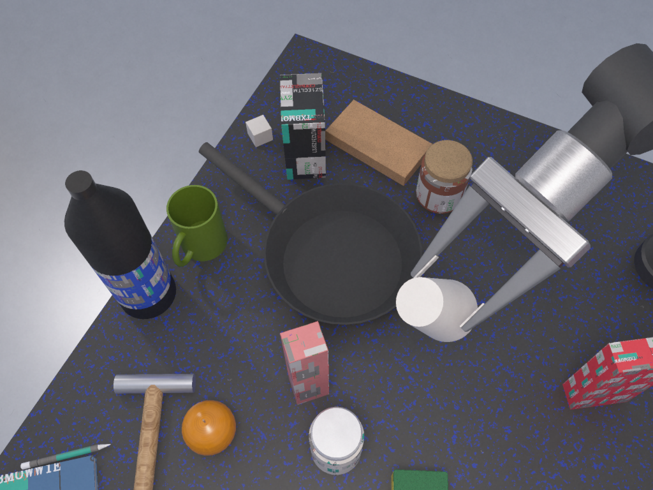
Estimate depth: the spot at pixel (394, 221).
It's roughly 104 cm from the lens.
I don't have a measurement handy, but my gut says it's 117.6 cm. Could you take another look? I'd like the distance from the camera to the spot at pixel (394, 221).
The spot at pixel (394, 221) sits about 104 cm away.
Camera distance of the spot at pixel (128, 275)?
Roughly 86.1 cm.
